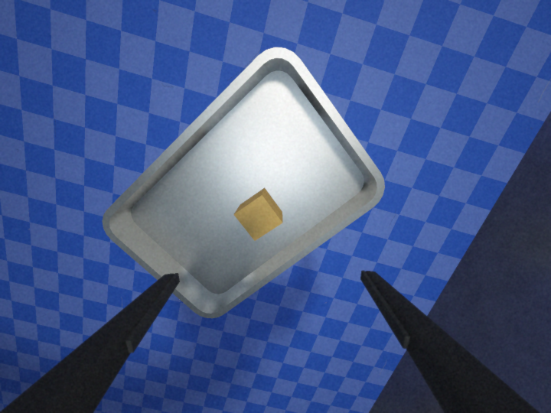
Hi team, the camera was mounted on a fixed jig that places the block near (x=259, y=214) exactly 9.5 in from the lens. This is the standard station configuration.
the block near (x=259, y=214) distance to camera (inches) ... 9.5
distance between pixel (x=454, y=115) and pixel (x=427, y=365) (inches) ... 10.9
